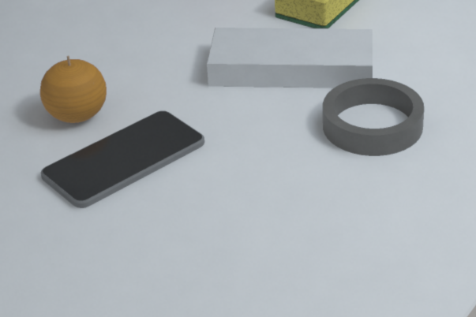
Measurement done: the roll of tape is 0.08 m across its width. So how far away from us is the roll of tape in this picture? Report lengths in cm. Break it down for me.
True size ≈ 8.0 cm (as stated)
Edges: (323, 117), (423, 117)
Apparent size = 423 - 323 = 100 px
Focal length ≈ 1120 px
Distance = focal length × true size / apparent size = 1120 × 8.0 / 100 = 89.6 cm
